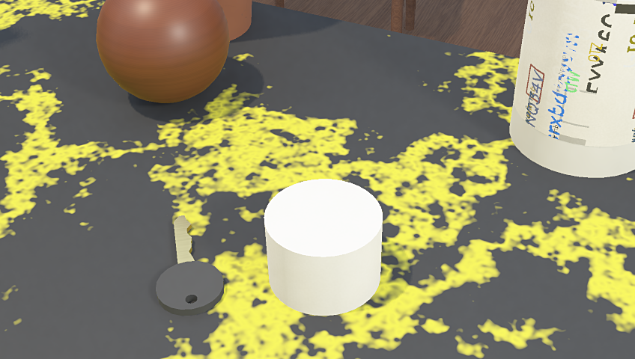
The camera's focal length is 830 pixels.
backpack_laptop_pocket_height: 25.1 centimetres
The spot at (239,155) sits 34 centimetres from the camera.
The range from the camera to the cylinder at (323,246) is 25.7 centimetres.
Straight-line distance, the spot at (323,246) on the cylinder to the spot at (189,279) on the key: 5.2 centimetres.
